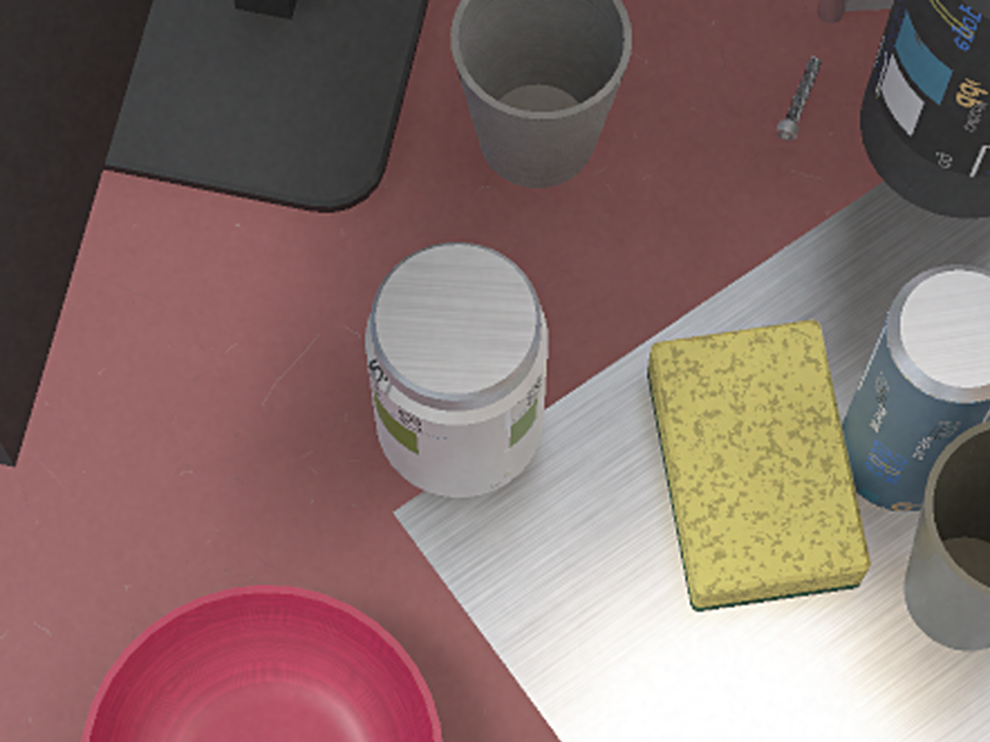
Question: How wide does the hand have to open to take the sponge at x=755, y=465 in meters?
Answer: 0.072 m

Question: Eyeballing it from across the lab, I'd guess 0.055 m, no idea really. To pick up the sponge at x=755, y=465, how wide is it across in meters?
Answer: 0.072 m

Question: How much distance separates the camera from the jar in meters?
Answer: 0.851 m

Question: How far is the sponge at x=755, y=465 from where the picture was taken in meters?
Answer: 0.929 m

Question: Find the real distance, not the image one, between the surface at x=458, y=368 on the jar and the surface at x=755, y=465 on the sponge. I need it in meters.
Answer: 0.144 m

